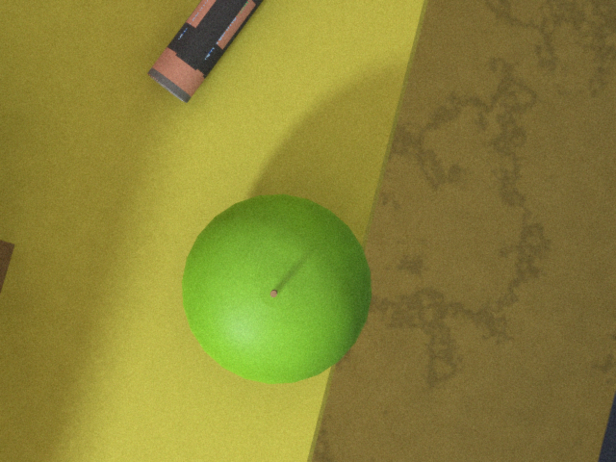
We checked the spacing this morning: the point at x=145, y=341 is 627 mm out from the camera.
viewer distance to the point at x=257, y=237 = 543 mm
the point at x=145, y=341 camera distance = 627 mm
